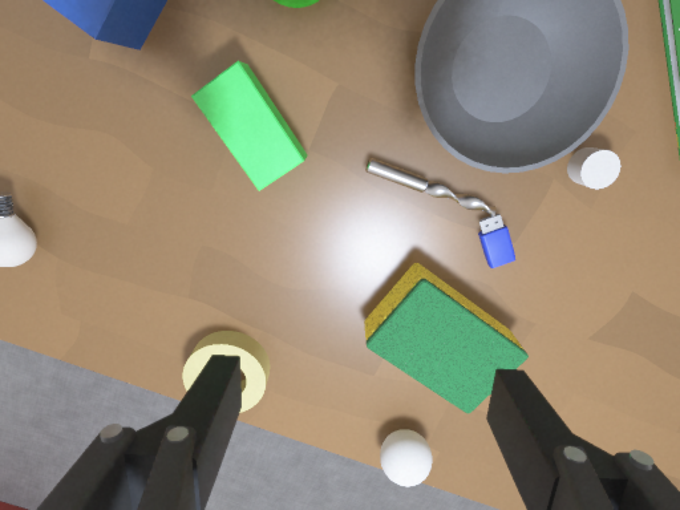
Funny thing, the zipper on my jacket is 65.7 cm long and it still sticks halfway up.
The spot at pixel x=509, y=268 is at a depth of 30.1 cm.
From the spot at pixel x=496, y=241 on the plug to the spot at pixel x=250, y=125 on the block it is 17.1 cm.
